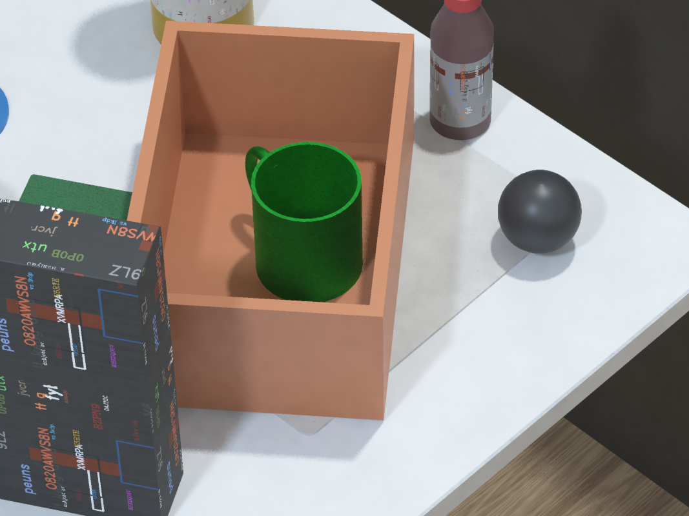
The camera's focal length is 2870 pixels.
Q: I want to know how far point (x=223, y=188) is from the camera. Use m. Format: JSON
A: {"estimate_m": 2.34}
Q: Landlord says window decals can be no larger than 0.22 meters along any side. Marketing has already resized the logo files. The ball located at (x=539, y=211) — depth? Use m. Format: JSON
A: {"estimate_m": 2.24}
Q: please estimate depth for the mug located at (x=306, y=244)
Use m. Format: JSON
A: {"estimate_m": 2.2}
